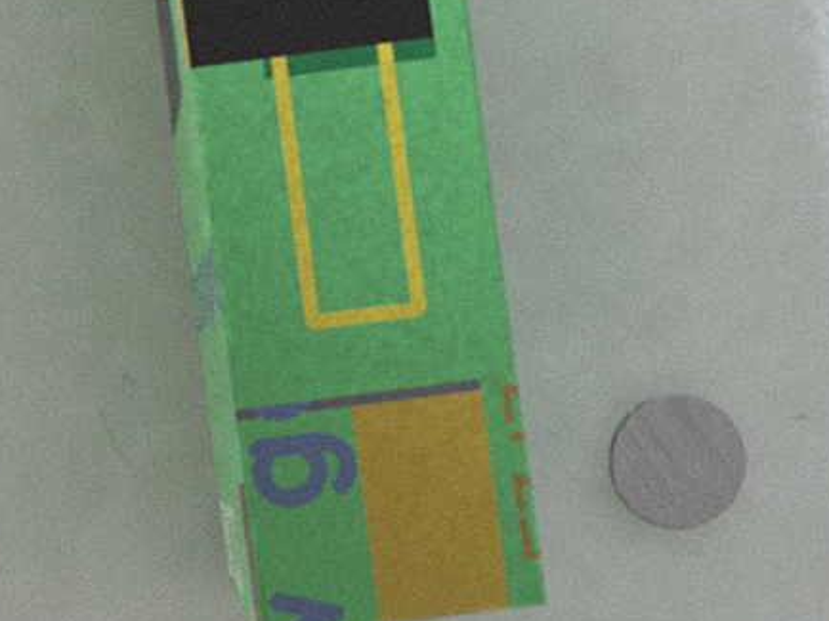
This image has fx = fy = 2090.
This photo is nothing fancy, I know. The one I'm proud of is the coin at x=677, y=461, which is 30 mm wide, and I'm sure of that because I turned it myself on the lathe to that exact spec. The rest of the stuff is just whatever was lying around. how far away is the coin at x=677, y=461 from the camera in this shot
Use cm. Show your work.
Physical size ~ 3.0 cm (your figure)
Opposite edges: (610, 461), (743, 461)
Size in the image = 743 - 610 = 133 px
Depth = focal length * physical size / size in the image = 2090 * 3.0 / 133 = 47.1 cm
